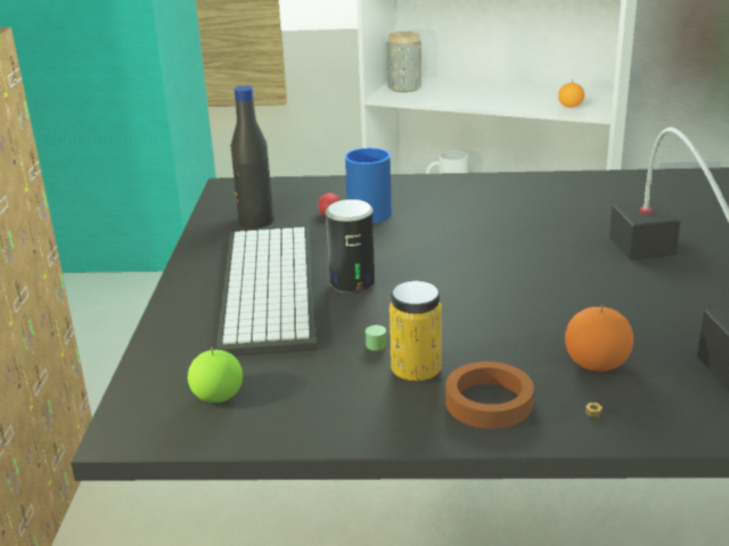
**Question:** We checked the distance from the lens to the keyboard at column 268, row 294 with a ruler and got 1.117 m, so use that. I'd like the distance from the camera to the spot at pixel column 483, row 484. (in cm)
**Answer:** Around 161.8 cm

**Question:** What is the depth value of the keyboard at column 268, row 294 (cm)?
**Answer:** 111.7 cm

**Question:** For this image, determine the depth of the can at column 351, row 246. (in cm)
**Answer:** Around 110.1 cm

